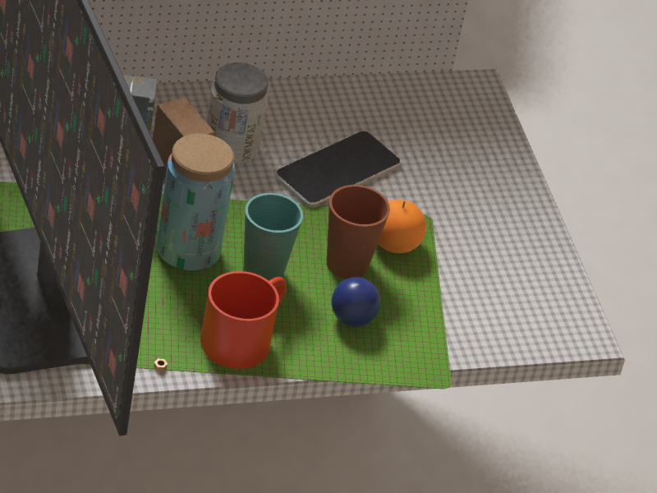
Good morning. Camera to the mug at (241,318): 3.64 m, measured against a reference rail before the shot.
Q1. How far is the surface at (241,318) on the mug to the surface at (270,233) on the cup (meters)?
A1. approx. 0.15 m

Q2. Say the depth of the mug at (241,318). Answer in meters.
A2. 3.64 m

